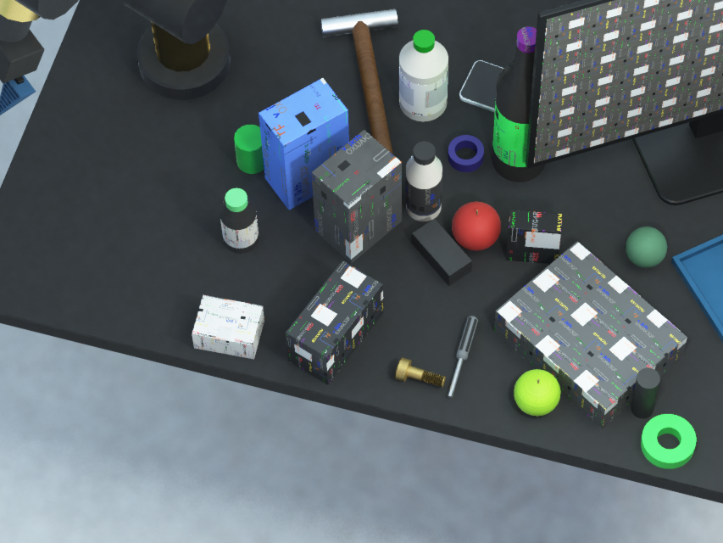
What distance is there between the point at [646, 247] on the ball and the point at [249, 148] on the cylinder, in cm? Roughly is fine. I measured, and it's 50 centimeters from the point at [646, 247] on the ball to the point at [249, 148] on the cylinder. 50 centimeters
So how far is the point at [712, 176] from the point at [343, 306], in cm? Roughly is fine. 51 centimeters
